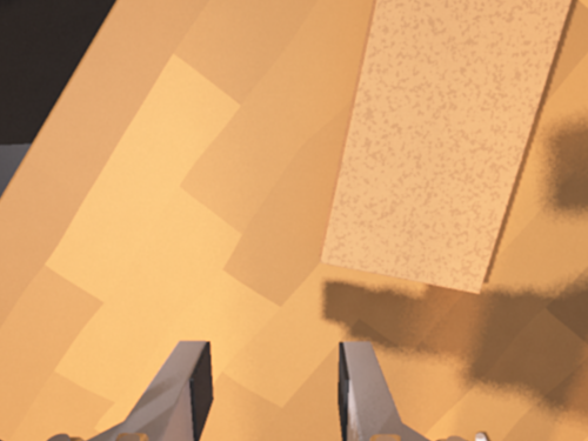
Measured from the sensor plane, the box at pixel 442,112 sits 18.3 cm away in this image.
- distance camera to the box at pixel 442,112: 18.3 cm
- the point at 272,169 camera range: 21.3 cm
